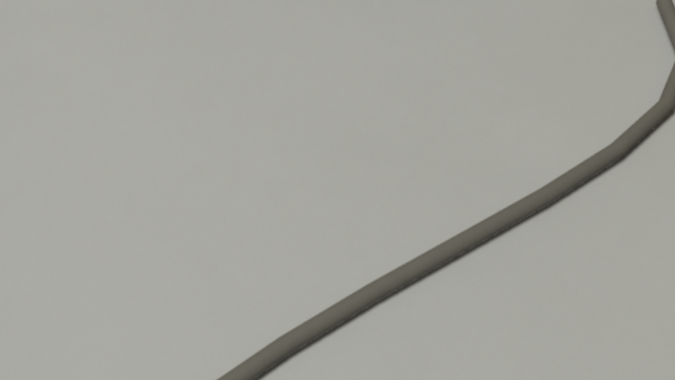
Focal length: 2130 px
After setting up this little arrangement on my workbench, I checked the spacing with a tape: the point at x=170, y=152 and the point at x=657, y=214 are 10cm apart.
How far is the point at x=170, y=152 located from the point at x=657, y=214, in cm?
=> 10cm.
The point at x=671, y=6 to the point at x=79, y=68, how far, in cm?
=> 13.9cm.
